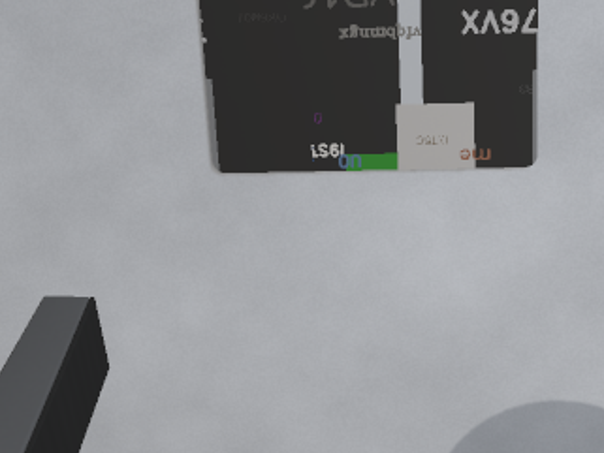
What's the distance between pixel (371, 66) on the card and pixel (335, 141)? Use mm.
22 millimetres.
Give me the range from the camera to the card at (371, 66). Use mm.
223 millimetres.
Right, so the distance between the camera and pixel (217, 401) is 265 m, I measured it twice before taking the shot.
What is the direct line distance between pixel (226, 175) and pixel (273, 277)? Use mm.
31 millimetres.
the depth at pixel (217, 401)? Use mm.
Roughly 265 millimetres. The 265 m figure must have the wrong number or unit.
